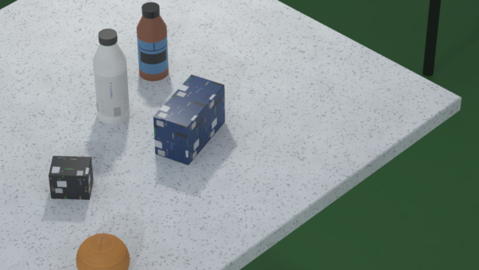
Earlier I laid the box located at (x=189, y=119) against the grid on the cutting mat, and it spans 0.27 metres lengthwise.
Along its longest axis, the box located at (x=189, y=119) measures 0.27 metres.
